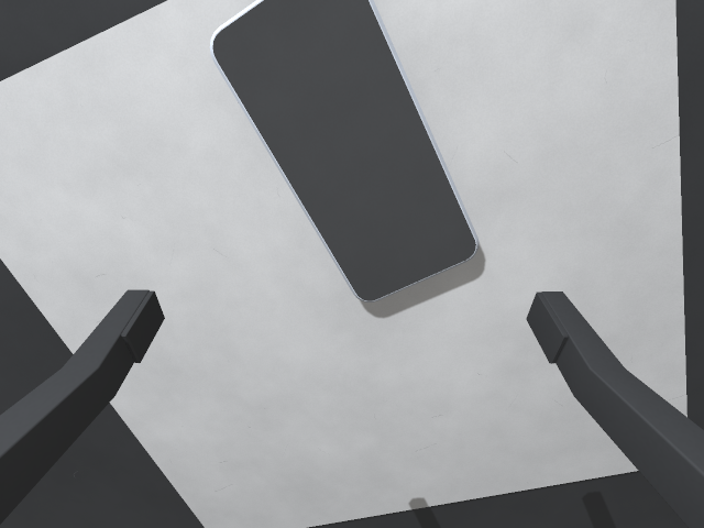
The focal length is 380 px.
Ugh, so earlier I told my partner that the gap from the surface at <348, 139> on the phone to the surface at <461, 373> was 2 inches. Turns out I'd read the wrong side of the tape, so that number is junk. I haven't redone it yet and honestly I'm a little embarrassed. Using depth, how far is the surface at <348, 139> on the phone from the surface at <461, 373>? 6.1 inches
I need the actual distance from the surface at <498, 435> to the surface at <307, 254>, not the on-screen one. 7 inches
